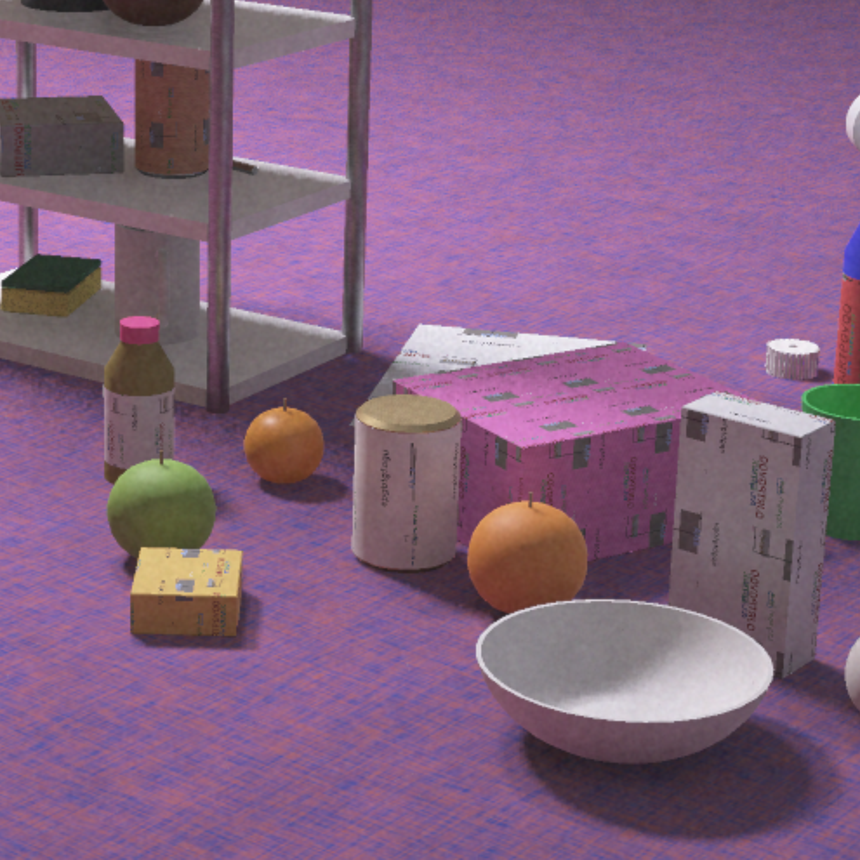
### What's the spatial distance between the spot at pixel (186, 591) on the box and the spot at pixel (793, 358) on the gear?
0.76 meters

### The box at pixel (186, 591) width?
0.07 meters

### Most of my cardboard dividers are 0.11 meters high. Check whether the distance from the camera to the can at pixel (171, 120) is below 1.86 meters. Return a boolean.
False

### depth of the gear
2.25 meters

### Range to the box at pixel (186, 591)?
1.7 meters

